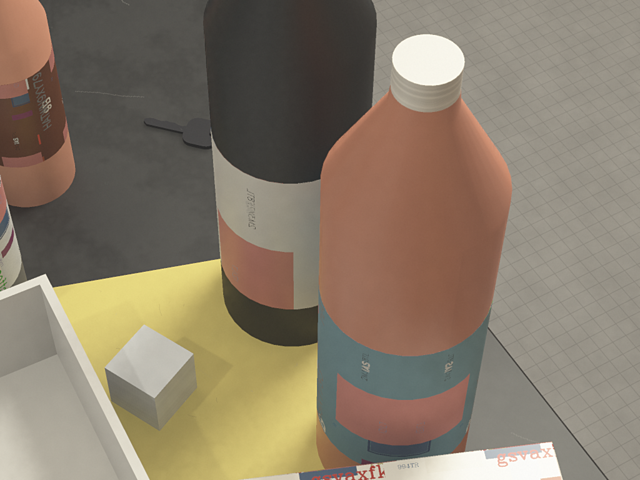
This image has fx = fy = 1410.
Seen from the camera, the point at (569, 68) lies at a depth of 217.5 cm.
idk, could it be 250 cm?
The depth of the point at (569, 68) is 217.5 cm.
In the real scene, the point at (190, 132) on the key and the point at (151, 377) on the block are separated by 22.4 cm, point to point.
